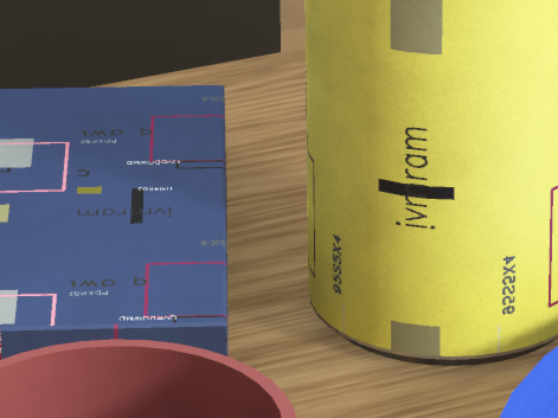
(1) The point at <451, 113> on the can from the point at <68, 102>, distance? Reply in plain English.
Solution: Just about 149mm.
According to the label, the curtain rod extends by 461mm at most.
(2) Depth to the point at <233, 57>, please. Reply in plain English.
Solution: Roughly 2503mm.
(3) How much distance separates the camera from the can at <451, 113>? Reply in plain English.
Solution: The can at <451, 113> sits about 875mm away.
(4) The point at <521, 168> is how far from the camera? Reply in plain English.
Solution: Roughly 885mm from the viewpoint.
